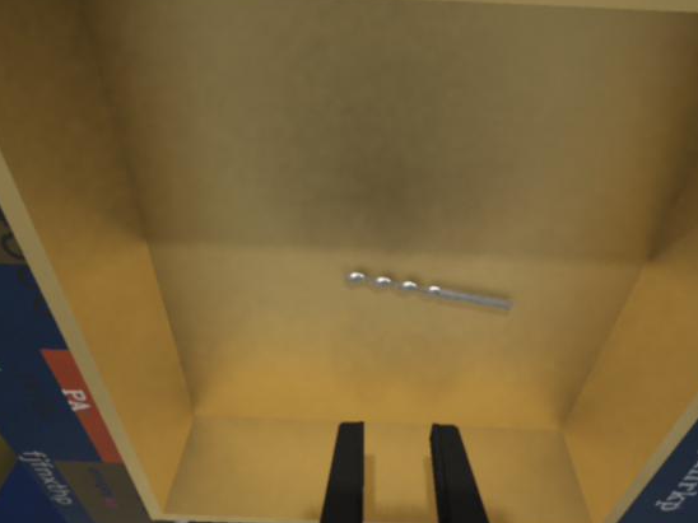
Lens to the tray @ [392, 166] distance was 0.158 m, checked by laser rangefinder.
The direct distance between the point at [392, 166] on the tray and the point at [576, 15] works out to 0.063 m.
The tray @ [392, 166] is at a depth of 0.158 m.
